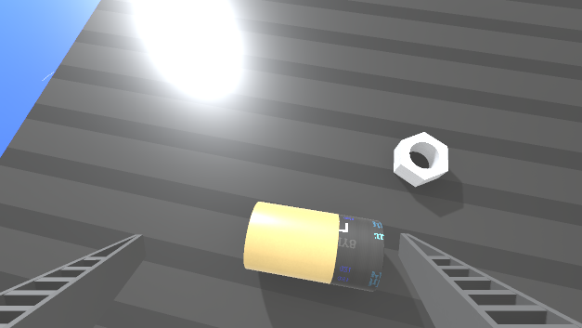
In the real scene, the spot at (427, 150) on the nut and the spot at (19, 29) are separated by 315 millimeters, point to point.
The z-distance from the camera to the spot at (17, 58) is 212 millimeters.
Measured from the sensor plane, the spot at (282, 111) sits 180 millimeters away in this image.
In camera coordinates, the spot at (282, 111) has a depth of 180 millimeters.
